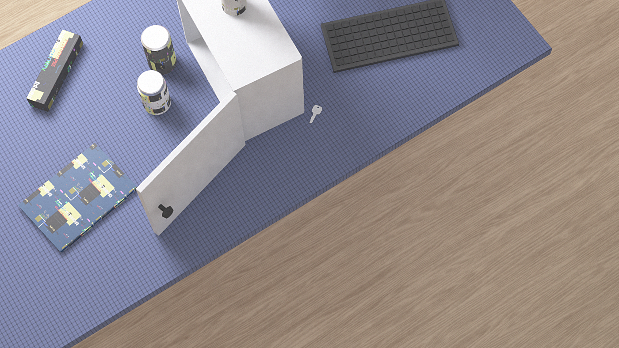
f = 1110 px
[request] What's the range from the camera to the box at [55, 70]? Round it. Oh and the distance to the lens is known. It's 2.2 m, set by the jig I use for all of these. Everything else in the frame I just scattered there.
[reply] 2.2 m.
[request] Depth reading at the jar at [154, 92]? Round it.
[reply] 2.1 m.
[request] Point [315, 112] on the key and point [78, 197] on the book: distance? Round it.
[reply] 0.5 m.
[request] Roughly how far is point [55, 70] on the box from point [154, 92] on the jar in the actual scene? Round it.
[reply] 0.2 m.
